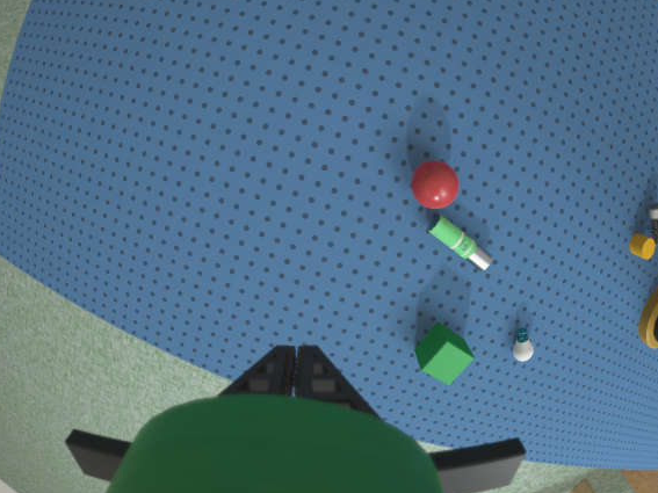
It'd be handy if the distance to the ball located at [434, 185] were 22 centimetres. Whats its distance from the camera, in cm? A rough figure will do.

Around 26 centimetres.

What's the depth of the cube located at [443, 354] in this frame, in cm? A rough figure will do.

The depth is 30 centimetres.

